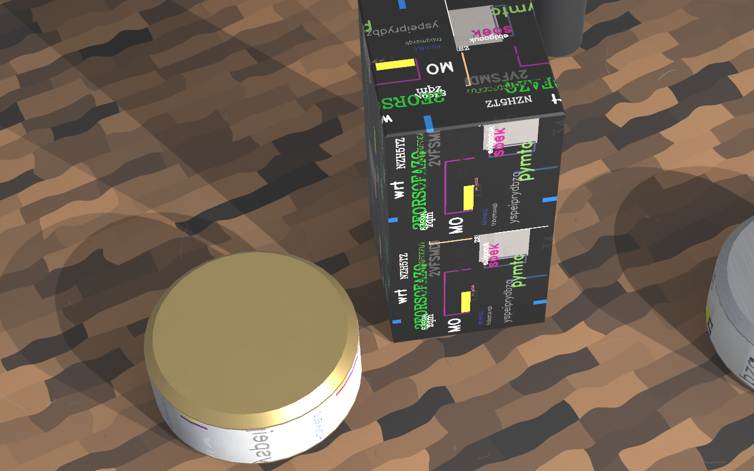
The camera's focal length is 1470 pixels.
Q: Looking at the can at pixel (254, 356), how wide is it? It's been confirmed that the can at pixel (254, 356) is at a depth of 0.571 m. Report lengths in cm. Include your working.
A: Depth ≈ 57.1 cm (as stated)
Endpoints: (146, 366), (359, 348)
Size in pixels = √((359 − 146)² + (366 − 348)²) = 214 px
Real size = depth × size in pixels / focal length = 57.1 × 214 / 1470 = 8.3 cm
